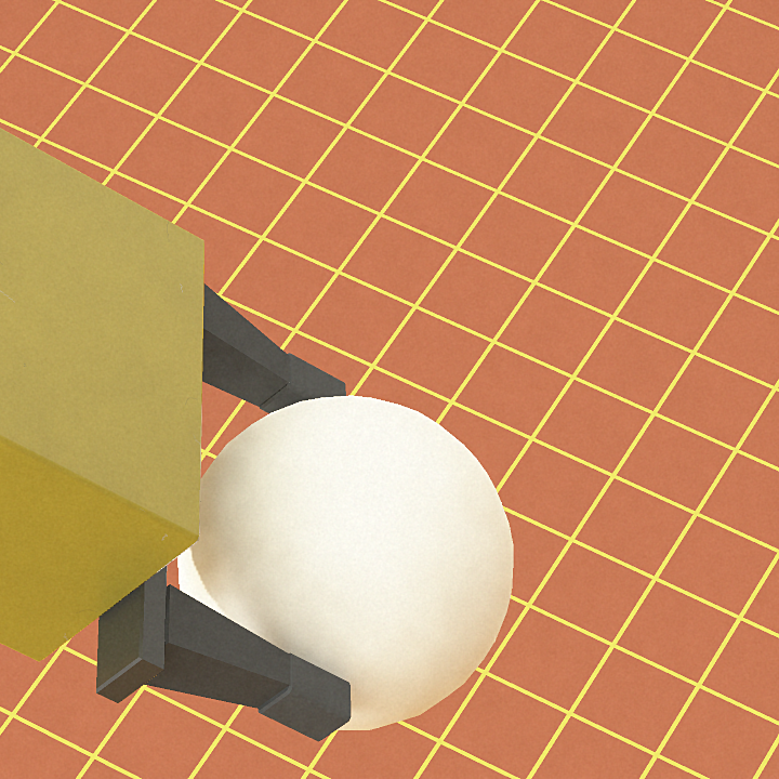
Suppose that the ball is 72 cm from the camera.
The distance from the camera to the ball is 72 cm.
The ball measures 6.5 cm across.
